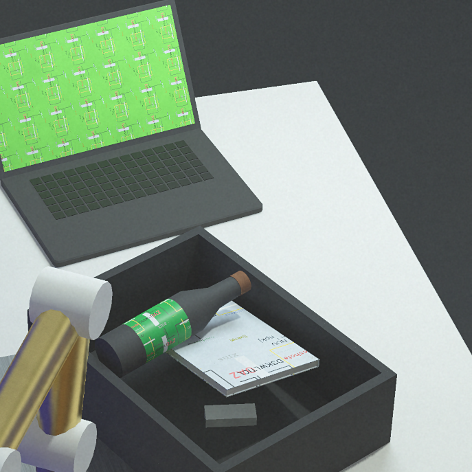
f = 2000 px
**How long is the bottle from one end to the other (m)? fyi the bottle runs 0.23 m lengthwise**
0.23 m

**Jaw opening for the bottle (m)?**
0.06 m

